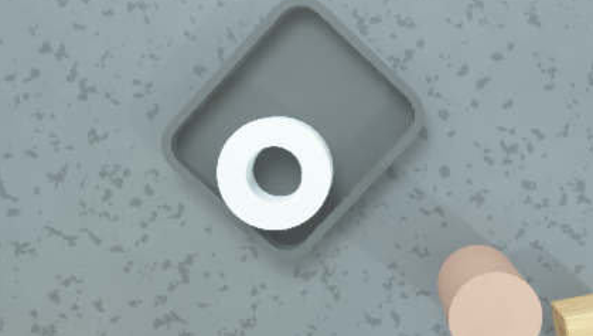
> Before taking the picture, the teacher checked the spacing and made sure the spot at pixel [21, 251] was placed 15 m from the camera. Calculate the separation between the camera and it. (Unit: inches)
About 14.9in, going by the photo. Is 15 m a typo?
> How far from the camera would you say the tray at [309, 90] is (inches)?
13.4in
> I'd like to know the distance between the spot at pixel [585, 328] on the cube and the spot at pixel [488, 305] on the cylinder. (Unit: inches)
2.8in
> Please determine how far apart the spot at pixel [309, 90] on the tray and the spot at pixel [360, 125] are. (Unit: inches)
1.4in
